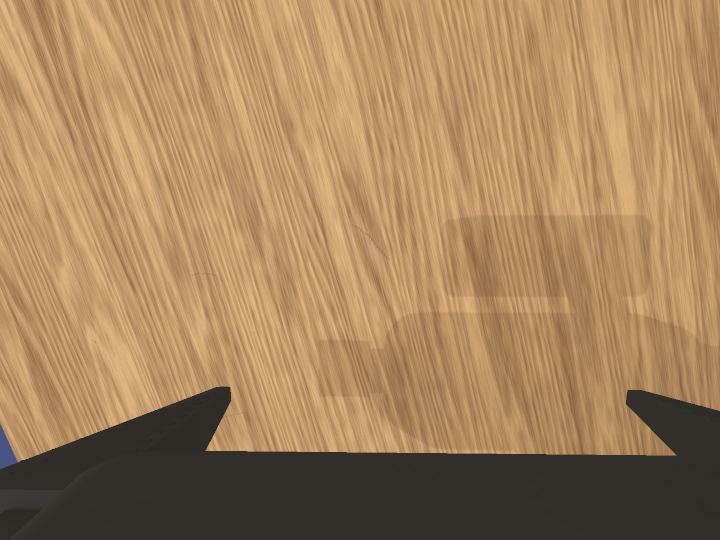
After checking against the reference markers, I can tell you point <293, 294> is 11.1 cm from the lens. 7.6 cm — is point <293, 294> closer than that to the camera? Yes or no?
no

